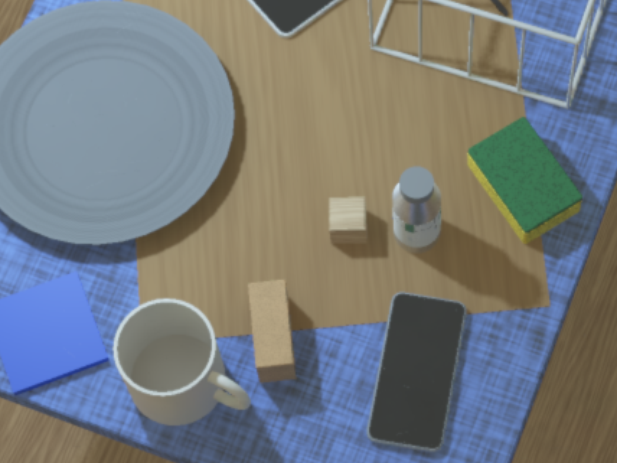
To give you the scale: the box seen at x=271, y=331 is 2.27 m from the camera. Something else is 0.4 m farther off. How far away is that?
2.67 m

